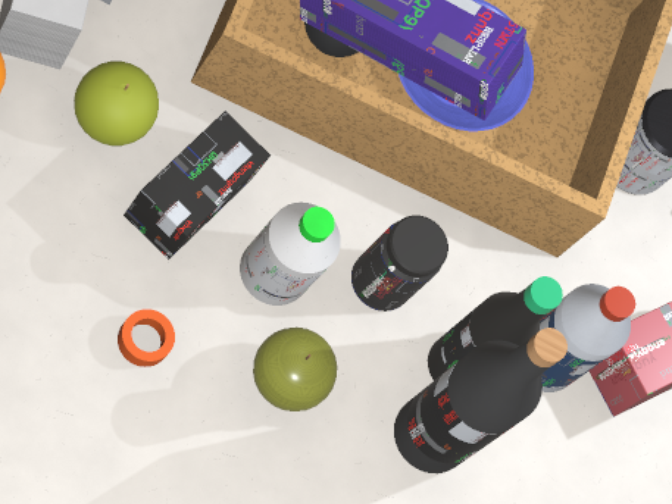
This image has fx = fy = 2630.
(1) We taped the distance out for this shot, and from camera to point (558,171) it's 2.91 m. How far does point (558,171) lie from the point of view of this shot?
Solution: 2.91 m
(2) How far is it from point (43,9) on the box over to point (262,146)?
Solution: 0.3 m
